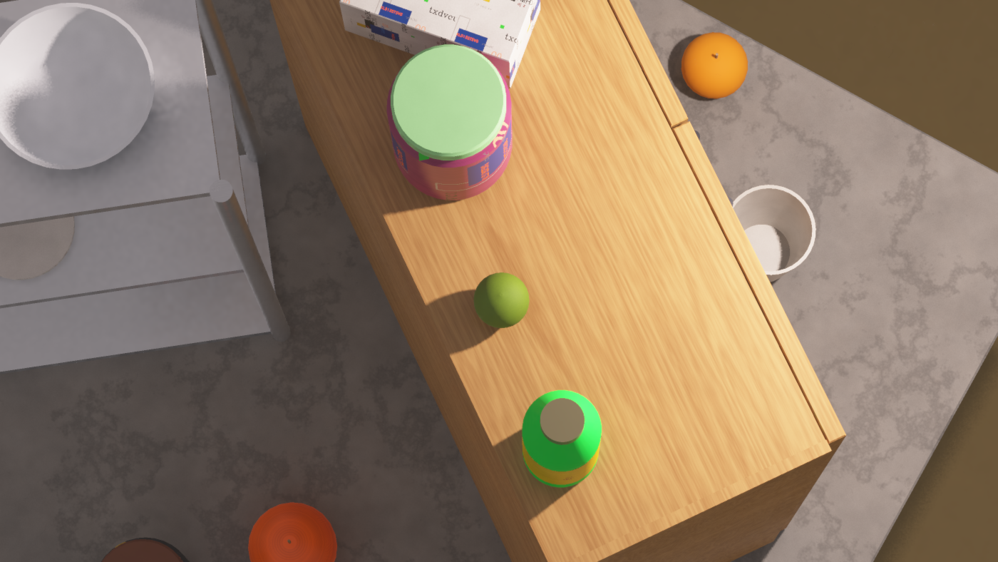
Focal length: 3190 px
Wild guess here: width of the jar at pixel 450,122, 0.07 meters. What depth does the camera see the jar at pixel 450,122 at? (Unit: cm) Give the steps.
Physical span ≈ 8.5 cm
Edges: (389, 124), (511, 121)
Span in the image = √((511 - 389)² + (124 - 121)²) = 122 px
Depth = focal length · physical span / span in the image = 3190 · 8.5 / 122 = 222.3 cm
